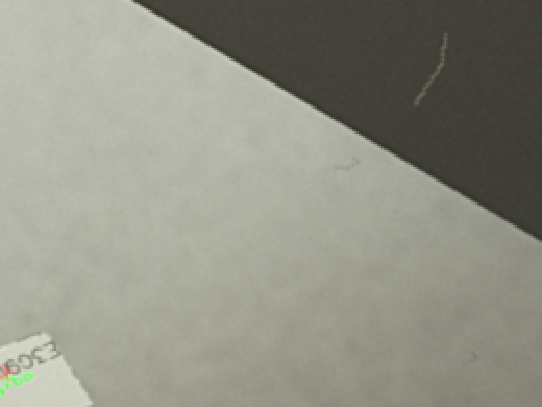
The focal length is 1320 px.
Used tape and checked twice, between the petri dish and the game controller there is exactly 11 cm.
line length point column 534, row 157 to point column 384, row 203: 3.7 cm
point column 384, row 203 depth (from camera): 32.7 cm
